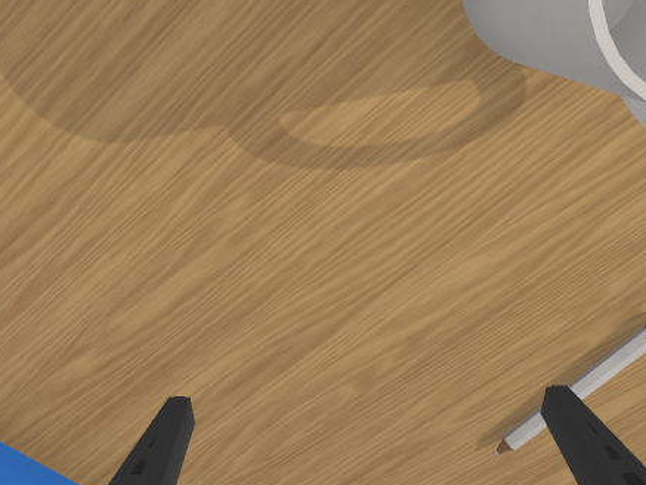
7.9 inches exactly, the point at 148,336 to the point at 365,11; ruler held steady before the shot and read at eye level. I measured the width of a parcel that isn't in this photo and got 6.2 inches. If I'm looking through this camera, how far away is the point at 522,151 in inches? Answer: Approximately 8.2 inches
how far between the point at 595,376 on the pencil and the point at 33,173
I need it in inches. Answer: Approximately 12.5 inches
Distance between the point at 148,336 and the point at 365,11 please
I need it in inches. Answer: 7.9 inches
